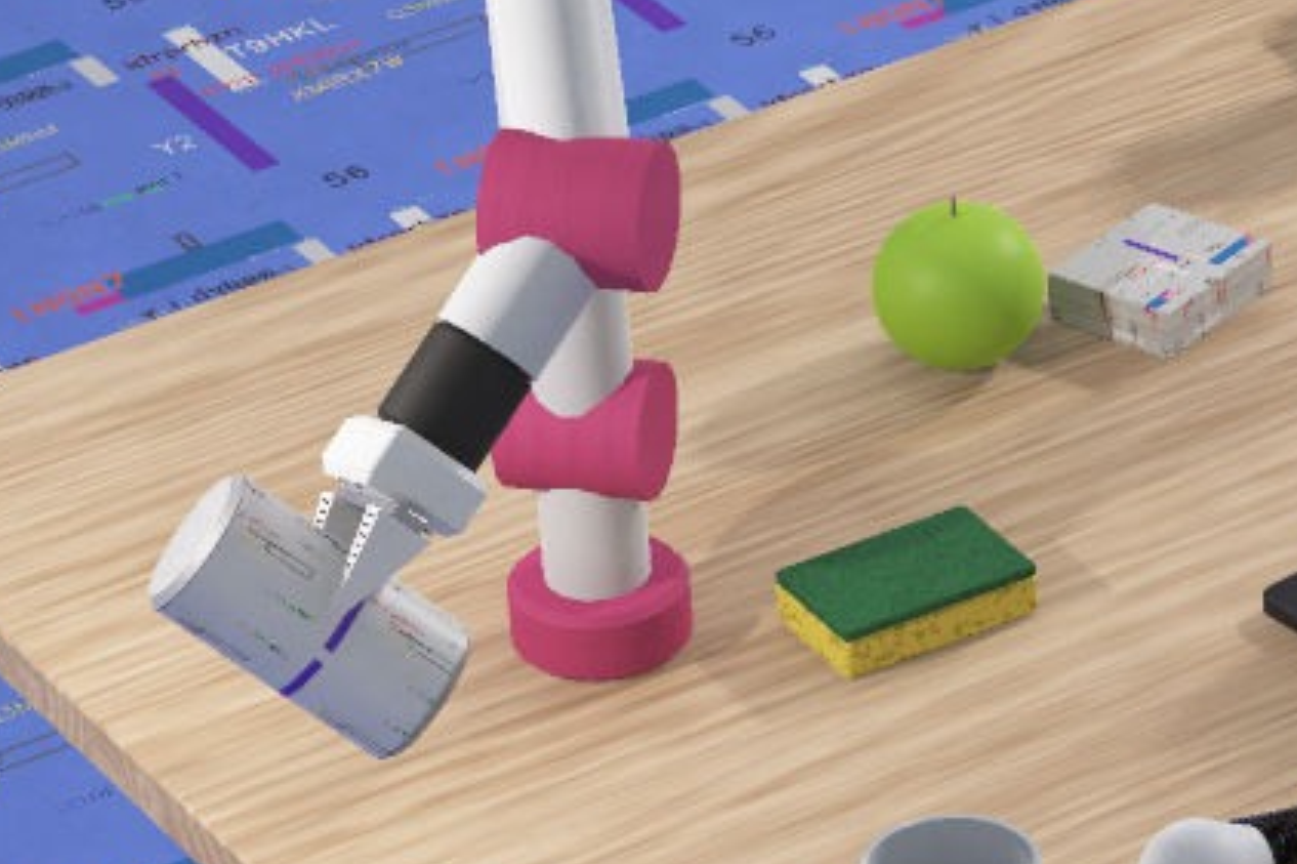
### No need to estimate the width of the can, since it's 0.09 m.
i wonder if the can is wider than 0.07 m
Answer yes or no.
Yes.

